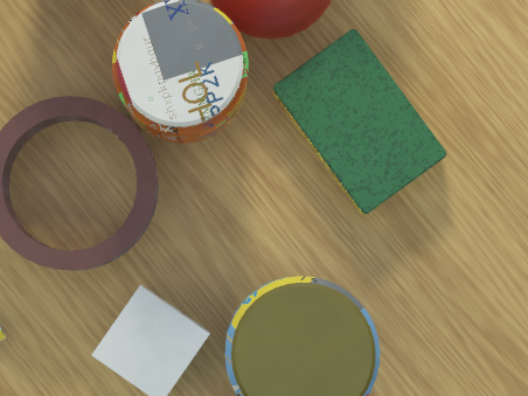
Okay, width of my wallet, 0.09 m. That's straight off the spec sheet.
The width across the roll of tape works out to 0.1 m.
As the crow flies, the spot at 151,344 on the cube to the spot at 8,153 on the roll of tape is 0.13 m.
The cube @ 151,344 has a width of 0.05 m.
